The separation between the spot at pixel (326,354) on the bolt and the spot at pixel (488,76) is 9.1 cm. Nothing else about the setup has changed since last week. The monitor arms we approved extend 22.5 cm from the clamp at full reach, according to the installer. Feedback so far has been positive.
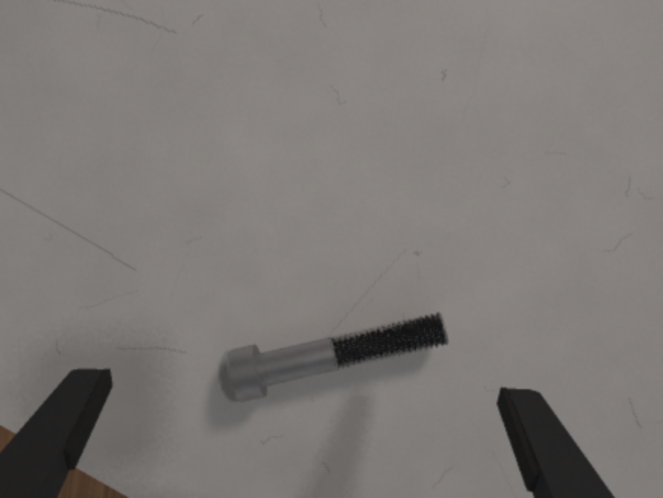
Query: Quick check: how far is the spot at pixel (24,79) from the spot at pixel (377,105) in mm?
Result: 102mm
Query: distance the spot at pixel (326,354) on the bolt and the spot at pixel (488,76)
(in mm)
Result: 91mm
